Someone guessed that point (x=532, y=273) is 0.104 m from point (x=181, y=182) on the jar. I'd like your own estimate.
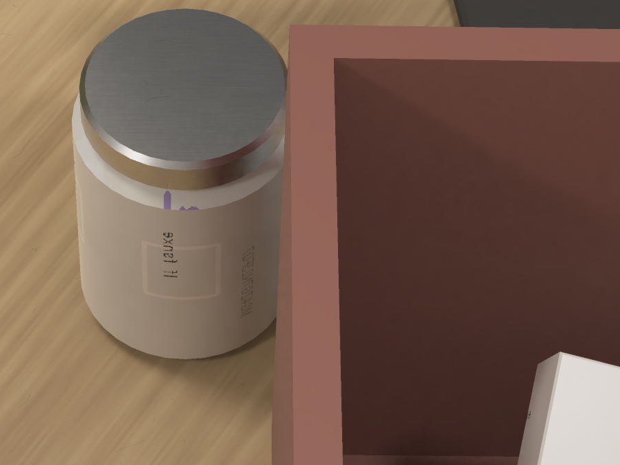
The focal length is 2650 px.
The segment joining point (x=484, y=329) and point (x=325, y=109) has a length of 0.151 m.
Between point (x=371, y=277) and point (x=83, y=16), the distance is 0.26 m.
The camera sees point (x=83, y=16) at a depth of 1.073 m.
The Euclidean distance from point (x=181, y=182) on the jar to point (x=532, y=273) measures 0.122 m.
